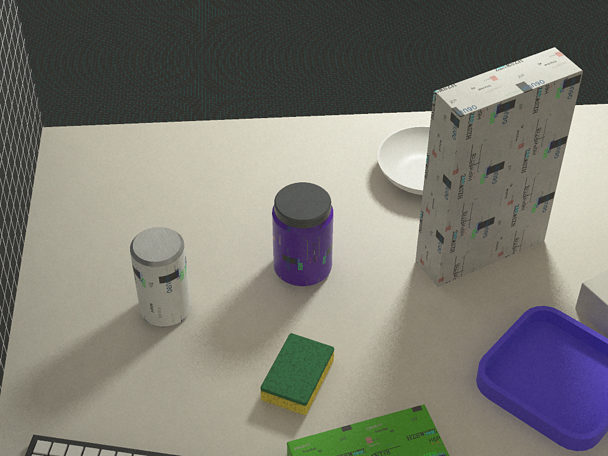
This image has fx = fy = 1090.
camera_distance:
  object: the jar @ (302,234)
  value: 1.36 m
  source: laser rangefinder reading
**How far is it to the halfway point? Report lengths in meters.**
0.68

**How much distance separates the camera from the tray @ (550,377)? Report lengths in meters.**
1.33

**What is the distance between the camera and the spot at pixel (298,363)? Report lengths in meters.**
1.32

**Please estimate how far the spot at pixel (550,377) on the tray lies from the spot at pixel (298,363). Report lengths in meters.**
0.31

